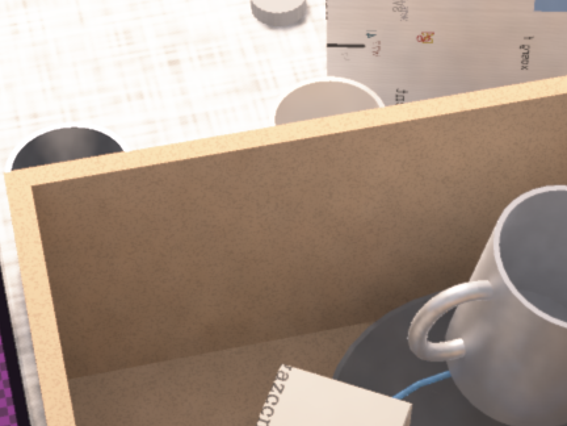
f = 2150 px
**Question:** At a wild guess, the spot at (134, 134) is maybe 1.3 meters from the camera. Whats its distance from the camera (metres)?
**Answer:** 1.4 meters.

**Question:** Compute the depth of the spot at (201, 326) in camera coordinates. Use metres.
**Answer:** 1.25 meters.

